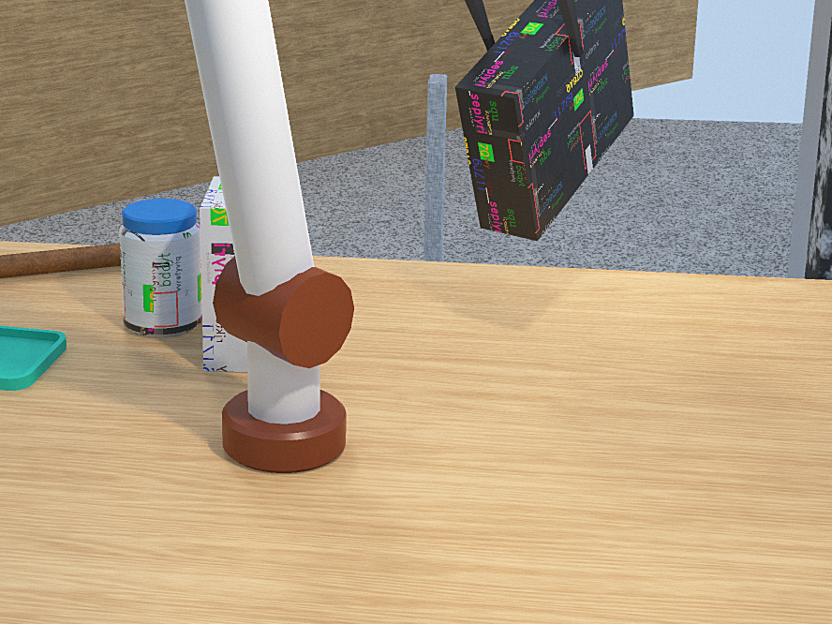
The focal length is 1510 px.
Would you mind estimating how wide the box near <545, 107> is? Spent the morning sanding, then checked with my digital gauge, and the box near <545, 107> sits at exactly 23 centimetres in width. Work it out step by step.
Actual size ~ 23.0 cm (as stated)
So the width is 23.0 cm.
